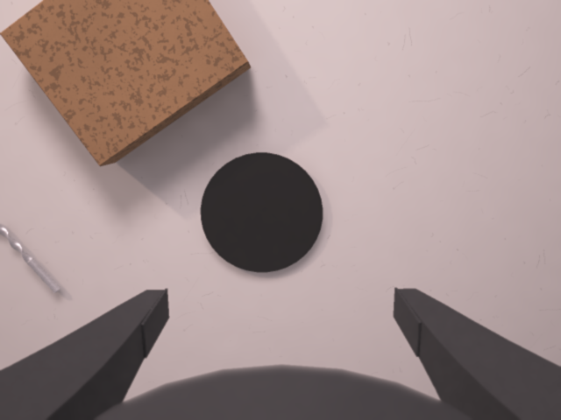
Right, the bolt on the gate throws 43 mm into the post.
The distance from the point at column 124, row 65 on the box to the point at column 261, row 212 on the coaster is 135 mm.
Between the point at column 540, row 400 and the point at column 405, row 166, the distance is 261 mm.
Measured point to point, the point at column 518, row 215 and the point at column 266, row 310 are 207 mm apart.
